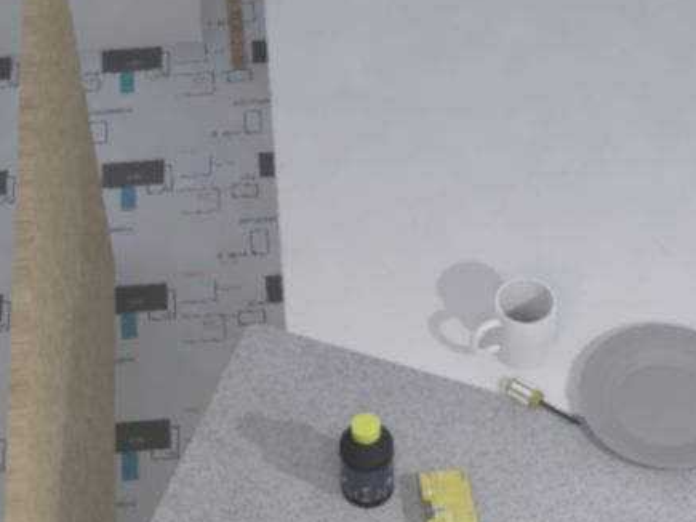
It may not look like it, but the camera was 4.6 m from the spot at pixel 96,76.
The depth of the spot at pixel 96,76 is 4.6 m.
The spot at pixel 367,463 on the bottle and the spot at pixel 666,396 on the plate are 0.46 m apart.
